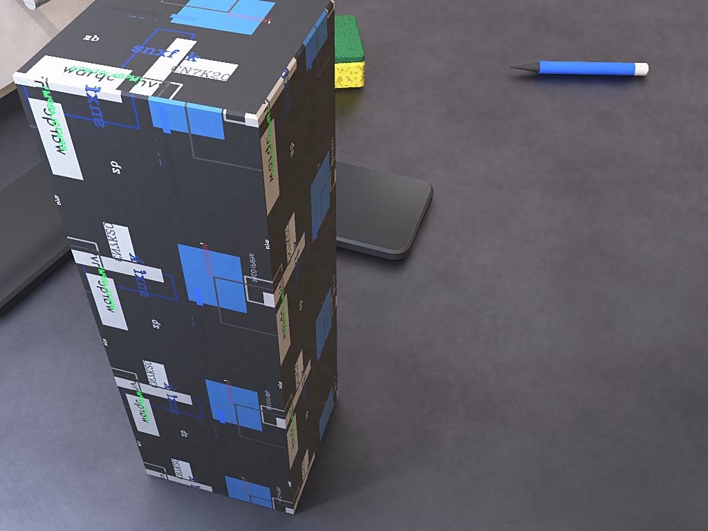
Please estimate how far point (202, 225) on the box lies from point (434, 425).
190 millimeters

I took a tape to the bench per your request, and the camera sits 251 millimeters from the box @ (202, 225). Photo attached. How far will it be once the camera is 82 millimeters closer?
169 millimeters

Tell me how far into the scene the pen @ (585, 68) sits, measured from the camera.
645 millimeters

